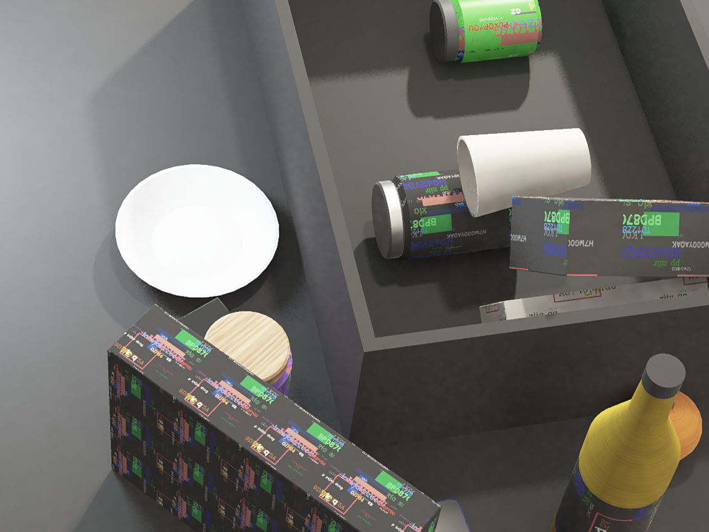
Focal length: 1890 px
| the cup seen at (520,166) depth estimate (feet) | 5.6 |
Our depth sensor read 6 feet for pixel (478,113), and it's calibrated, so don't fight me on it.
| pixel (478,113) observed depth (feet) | 6 |
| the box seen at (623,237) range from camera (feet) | 5.1 |
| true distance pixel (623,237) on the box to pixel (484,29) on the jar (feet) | 1.1 |
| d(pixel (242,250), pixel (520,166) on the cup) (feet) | 0.9 |
